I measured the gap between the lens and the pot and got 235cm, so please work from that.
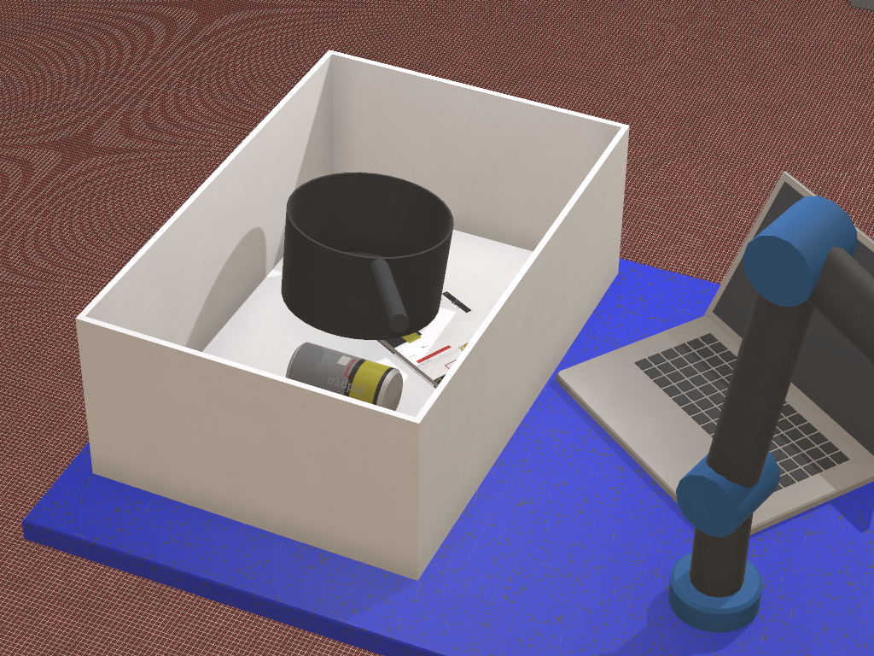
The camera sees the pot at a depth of 235cm.
